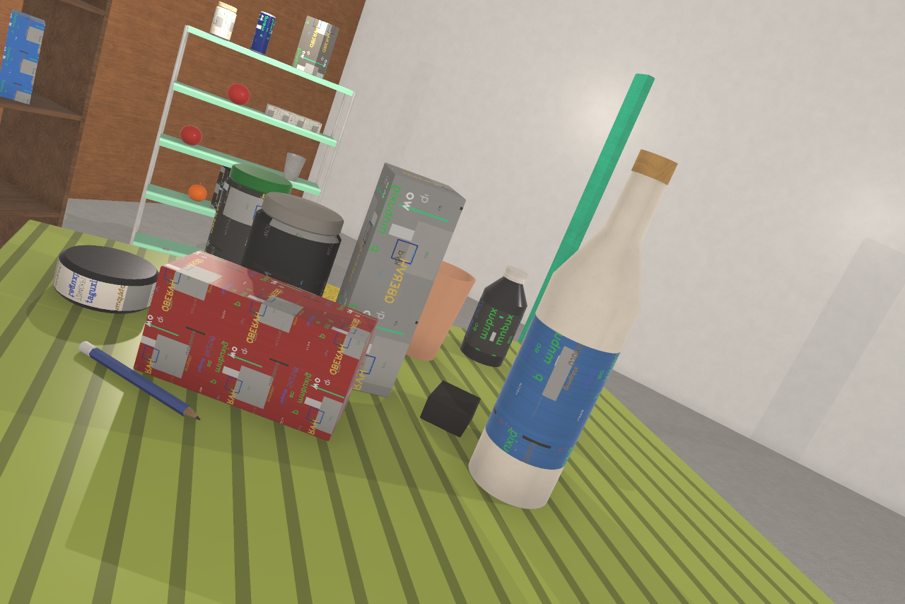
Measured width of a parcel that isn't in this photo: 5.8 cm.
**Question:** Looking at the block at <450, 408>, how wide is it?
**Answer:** 4.6 cm

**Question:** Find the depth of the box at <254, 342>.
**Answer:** 49.5 cm

